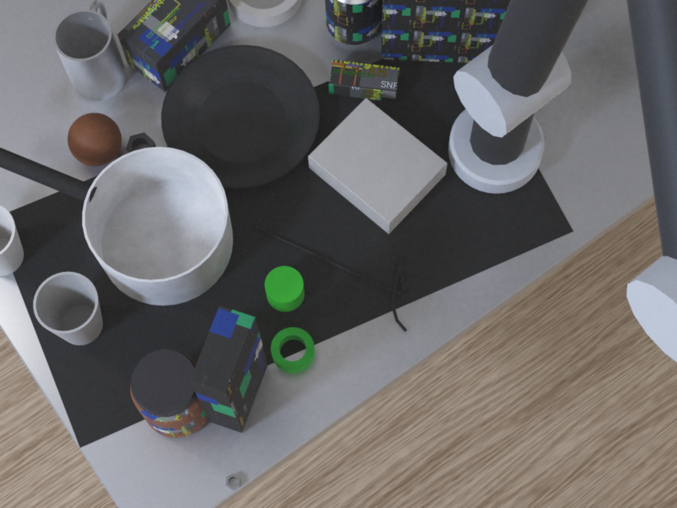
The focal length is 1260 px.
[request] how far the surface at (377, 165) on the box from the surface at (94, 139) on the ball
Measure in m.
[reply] 0.35
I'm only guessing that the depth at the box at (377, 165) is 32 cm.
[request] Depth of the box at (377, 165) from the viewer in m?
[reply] 1.55
